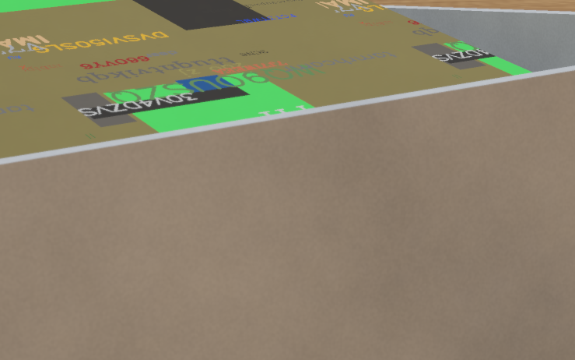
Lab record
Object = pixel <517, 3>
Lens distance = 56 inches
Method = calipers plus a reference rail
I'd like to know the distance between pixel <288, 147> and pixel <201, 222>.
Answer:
Straight line: 0.9 inches.
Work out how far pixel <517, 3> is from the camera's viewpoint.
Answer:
56 inches.
